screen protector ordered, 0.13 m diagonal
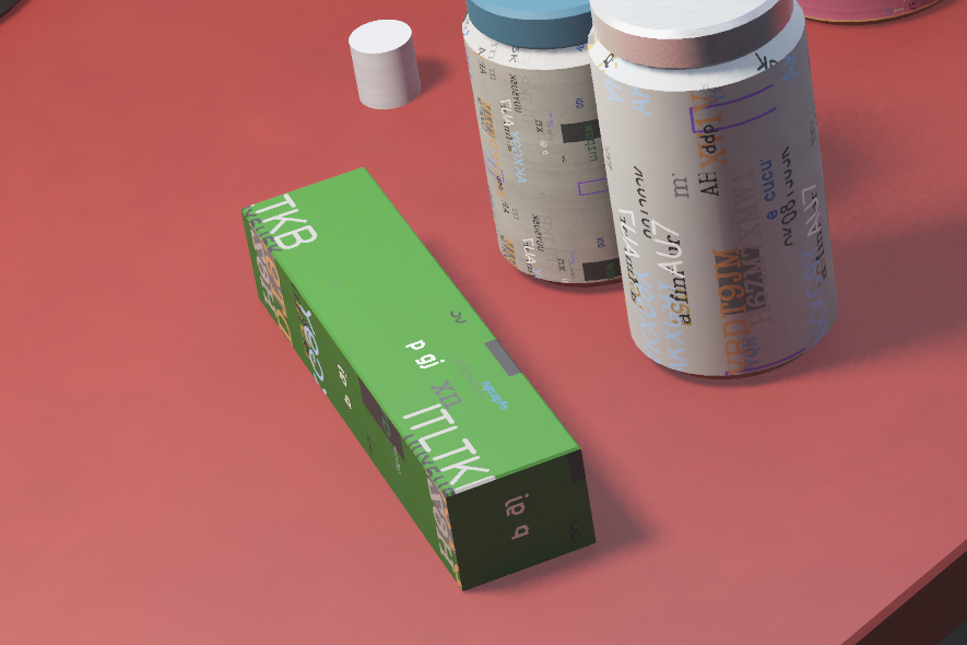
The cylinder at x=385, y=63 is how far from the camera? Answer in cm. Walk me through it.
Physical size ≈ 2.3 cm
Endpoints: (354, 70), (415, 58)
Size in the image = √((415 - 354)² + (70 - 58)²) = 62 px
Focal length ≈ 4600 px
Distance = focal length · physical size / size in the image = 4600 · 2.3 / 62 = 170.6 cm
